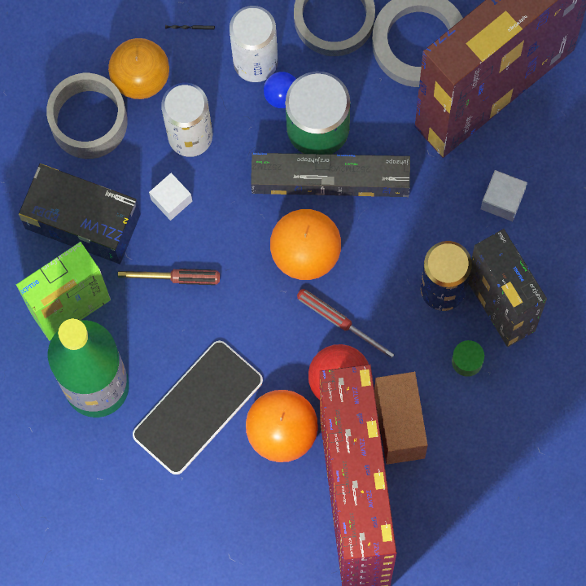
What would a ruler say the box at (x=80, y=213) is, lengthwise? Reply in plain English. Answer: 0.13 metres, roughly.
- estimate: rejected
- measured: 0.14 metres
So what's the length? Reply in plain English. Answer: 0.14 metres end to end.
